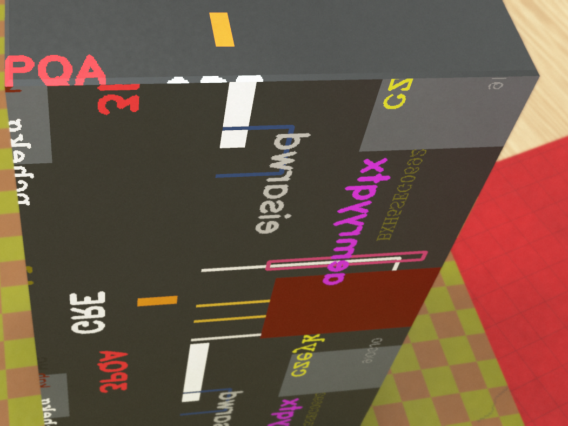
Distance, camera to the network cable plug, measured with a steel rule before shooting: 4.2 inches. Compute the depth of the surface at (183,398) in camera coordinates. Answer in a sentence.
The camera sees the surface at (183,398) at a depth of 10 inches.

